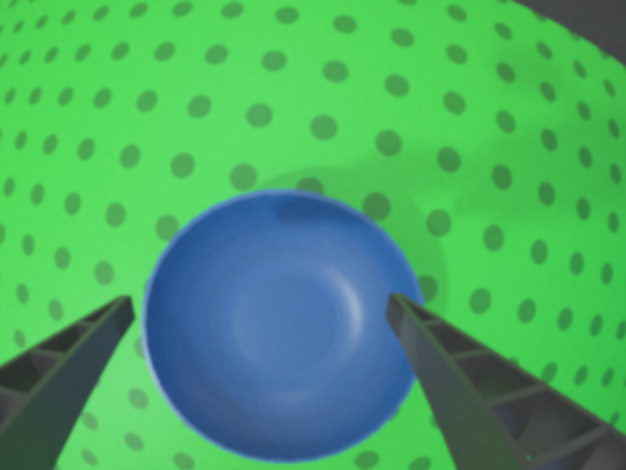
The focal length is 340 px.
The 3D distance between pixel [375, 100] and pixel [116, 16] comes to 25 cm.
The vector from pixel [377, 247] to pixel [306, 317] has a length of 7 cm.
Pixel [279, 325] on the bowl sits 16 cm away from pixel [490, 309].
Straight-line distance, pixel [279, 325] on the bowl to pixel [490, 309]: 16 cm.
